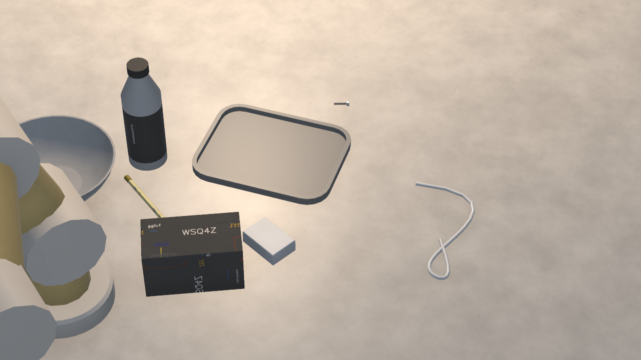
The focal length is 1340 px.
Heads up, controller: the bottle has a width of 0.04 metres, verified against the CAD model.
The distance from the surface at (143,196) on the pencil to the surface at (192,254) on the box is 0.15 metres.
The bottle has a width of 0.04 metres.
